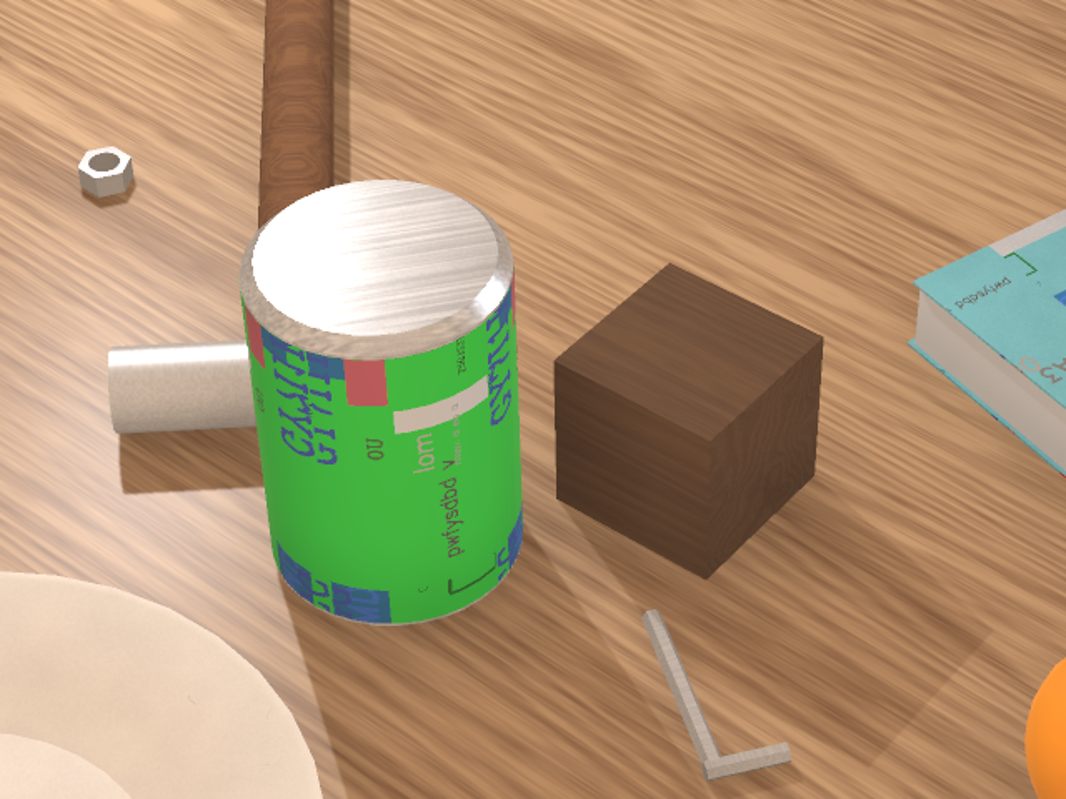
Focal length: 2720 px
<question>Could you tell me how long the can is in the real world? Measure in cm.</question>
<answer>~12.6 cm</answer>
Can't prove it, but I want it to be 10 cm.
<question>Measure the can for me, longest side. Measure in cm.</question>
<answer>~12.6 cm</answer>
